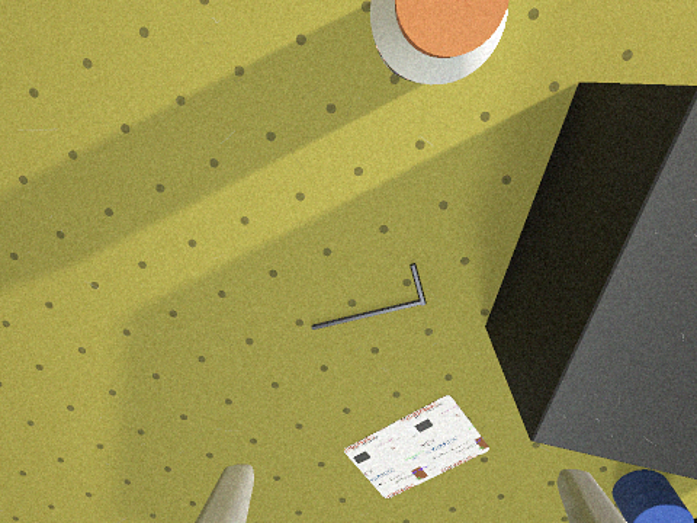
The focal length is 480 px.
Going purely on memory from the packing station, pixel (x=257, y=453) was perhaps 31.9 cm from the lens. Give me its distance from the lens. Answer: 34.1 cm.
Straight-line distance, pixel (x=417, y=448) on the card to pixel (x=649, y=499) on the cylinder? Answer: 14.8 cm.
